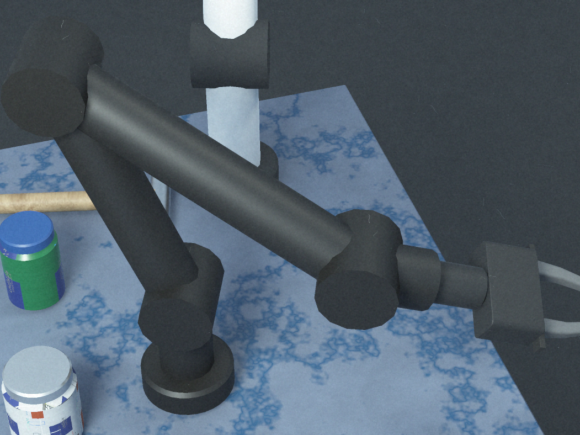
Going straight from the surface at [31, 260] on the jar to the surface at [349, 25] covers 6.2 feet.
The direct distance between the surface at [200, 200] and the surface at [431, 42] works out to 6.8 feet.
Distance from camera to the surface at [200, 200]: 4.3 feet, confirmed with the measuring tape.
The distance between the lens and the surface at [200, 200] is 4.3 feet.
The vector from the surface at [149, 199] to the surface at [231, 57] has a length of 1.1 feet.
